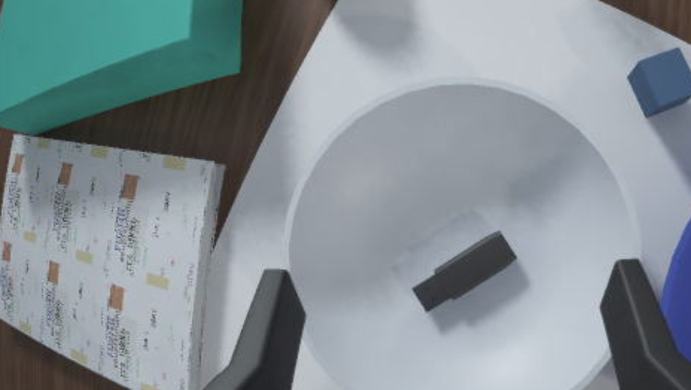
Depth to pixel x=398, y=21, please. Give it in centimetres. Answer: 22
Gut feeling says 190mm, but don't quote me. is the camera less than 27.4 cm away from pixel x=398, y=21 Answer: Yes.
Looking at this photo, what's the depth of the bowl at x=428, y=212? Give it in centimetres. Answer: 20.2
